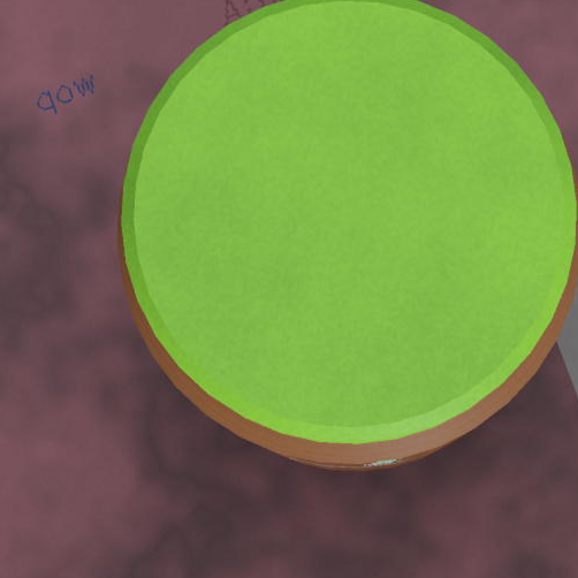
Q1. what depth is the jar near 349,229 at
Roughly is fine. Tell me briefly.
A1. Close to 0.29 m.

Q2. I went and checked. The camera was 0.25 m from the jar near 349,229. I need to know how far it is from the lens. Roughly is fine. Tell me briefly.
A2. It's 0.25 m away.

